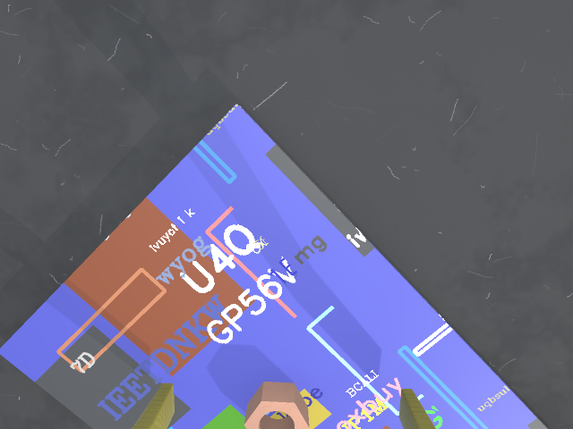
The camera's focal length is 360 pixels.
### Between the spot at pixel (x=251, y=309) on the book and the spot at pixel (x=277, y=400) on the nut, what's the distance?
4cm.

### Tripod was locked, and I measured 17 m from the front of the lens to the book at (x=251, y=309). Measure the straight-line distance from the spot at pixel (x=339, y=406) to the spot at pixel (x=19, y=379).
16cm.

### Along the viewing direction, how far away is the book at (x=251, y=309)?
Roughly 17cm. The 17 m figure must have the wrong number or unit.

